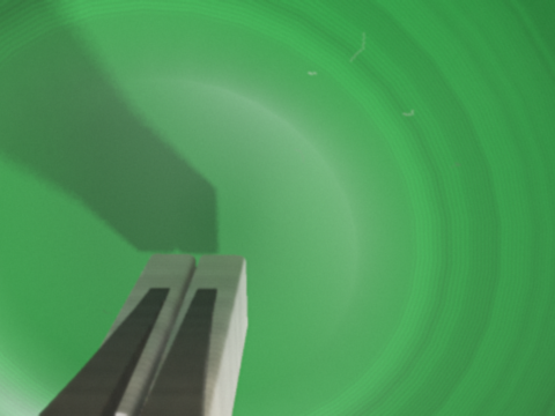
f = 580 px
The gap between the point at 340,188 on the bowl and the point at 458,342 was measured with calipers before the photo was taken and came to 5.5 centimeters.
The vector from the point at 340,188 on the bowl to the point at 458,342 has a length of 5.5 centimeters.
